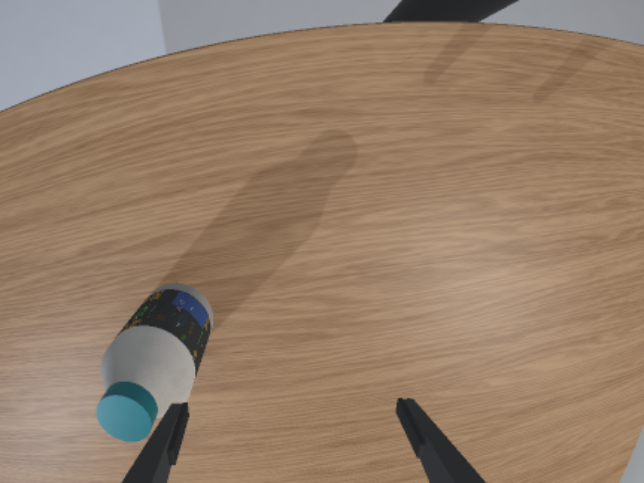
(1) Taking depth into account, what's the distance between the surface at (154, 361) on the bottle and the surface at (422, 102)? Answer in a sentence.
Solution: The segment joining the surface at (154, 361) on the bottle and the surface at (422, 102) has a length of 9.7 inches.
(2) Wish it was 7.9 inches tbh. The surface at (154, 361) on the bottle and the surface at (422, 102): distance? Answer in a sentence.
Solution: Measured point to point, the surface at (154, 361) on the bottle and the surface at (422, 102) are 9.7 inches apart.
